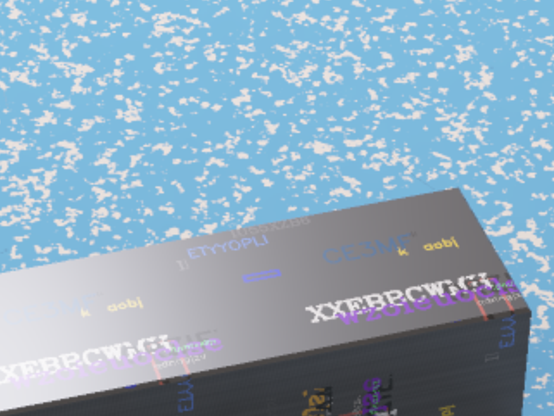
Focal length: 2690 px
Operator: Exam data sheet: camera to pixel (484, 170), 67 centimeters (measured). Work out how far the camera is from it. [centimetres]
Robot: 67 centimeters
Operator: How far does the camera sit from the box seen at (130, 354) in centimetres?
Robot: About 56 centimeters
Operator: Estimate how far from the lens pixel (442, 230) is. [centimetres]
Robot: About 59.3 centimeters
